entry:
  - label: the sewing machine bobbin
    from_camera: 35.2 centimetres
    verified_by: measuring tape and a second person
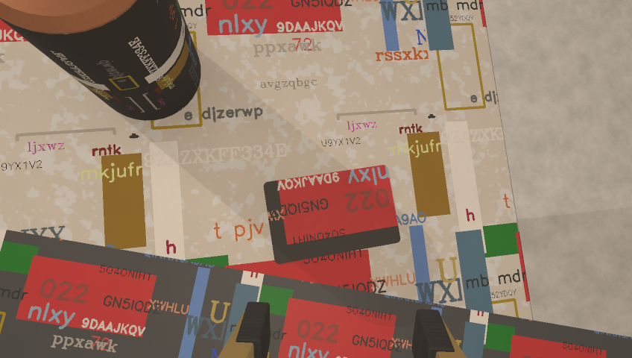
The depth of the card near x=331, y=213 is 26.1 centimetres.
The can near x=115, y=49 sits 15.8 centimetres from the camera.
